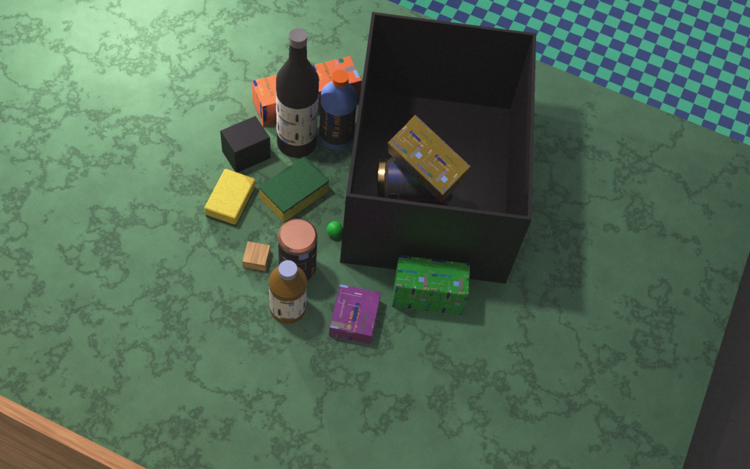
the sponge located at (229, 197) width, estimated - 7 cm.
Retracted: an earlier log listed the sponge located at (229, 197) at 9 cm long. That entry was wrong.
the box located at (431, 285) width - 13 cm.
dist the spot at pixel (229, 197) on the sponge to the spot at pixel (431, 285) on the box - 40 cm.
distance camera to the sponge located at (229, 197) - 180 cm.
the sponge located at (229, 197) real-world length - 10 cm.
